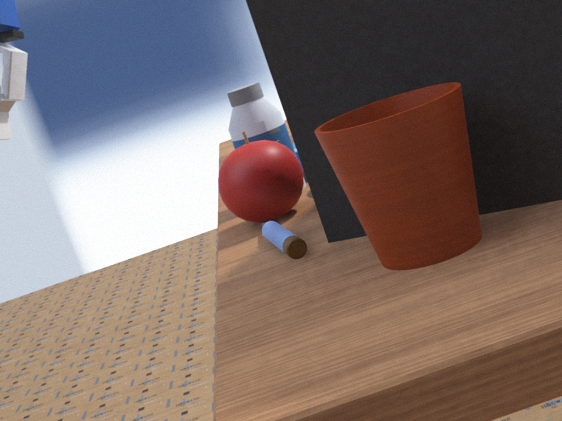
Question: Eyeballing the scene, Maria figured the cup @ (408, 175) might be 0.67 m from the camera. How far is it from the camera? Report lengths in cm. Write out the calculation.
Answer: True size ≈ 6.5 cm
Endpoints: (350, 201), (471, 161)
Size in the image = sqrt((471 - 350)^2 + (201 - 161)^2) = 127 px
Focal length ≈ 880 px
Distance from the camera = focal length * true size / size in the image = 880 * 6.5 / 127 = 45.0 cm
